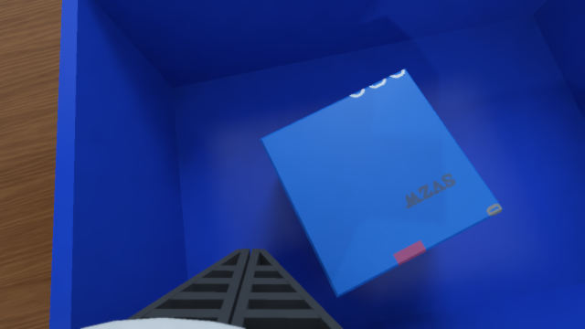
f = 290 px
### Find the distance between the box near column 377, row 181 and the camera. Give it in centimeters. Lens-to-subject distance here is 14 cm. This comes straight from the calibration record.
14 cm

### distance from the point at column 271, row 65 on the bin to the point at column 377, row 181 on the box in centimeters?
15.7 cm

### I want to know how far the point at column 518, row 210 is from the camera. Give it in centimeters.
21.1 cm

